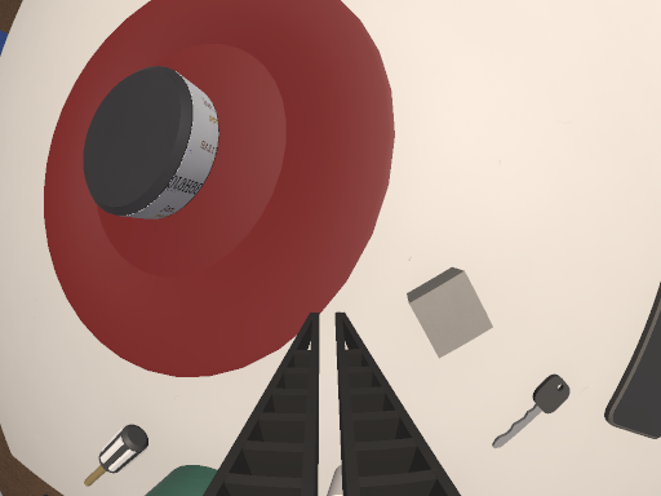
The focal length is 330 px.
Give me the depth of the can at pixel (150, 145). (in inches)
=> 5.4 in
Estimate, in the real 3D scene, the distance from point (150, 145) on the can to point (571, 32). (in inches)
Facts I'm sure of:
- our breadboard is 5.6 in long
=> 9.8 in
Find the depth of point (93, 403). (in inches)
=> 7.8 in
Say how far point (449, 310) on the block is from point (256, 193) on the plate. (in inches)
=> 4.3 in
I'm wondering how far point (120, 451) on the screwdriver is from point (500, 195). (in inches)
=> 11.3 in
